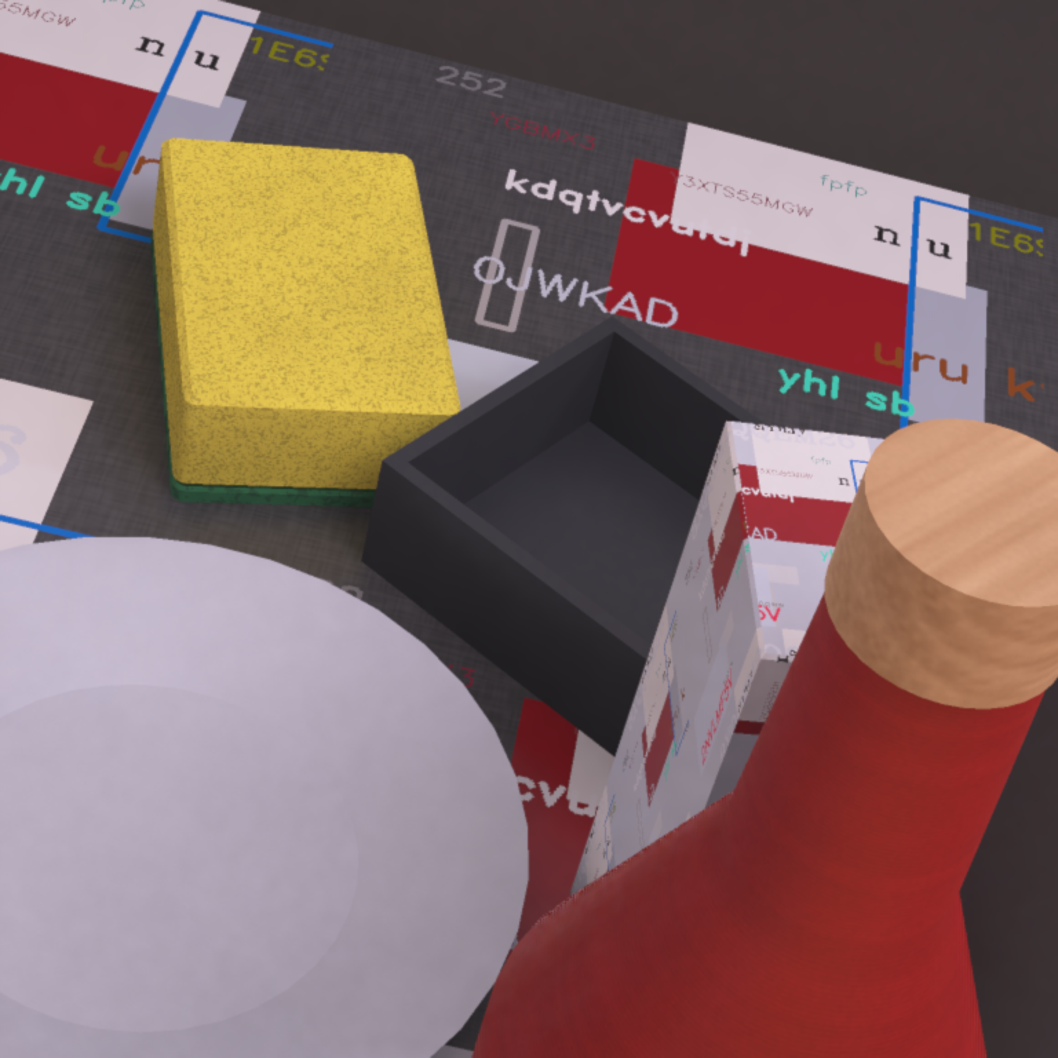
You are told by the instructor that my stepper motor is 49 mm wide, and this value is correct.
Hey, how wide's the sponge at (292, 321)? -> 79 mm wide.
